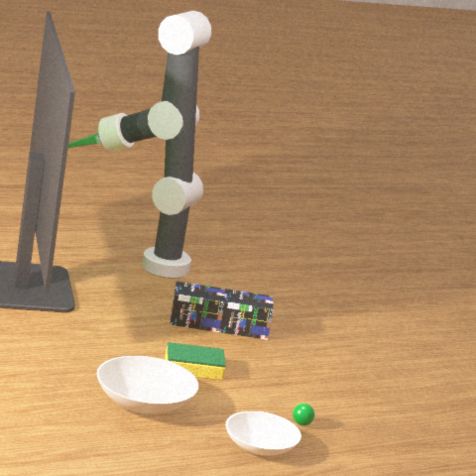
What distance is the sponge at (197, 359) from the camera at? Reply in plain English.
It's about 2.59m away.
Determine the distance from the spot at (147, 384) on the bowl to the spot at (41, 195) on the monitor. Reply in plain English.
My estimate is 0.46m.
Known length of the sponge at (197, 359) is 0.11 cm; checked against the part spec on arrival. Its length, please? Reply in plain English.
That 0.11 cm doesn't fit this picture. I'd estimate 0.11m.
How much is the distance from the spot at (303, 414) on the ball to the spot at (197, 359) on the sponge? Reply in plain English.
They're about 0.24m apart.
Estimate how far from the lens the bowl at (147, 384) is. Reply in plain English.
The camera is 2.51m from the bowl at (147, 384).
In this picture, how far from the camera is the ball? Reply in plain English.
Its depth is about 2.46m.
